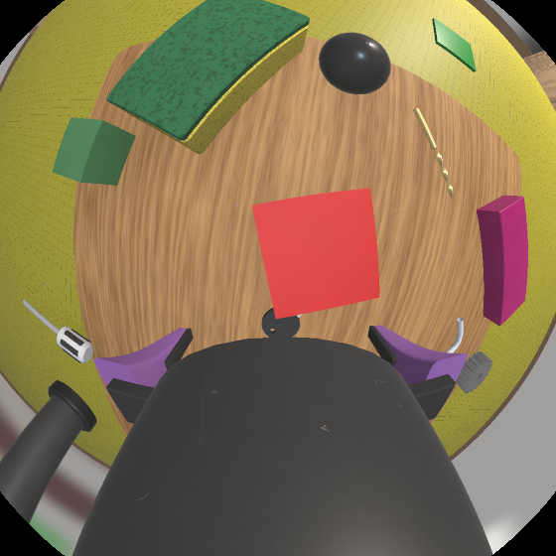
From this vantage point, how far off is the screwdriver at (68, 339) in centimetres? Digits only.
12.9
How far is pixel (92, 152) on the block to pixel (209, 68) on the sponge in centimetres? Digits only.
7.8
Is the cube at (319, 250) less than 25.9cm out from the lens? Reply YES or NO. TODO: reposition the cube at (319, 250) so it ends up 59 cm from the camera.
YES
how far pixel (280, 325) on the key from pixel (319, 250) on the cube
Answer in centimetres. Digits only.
7.3
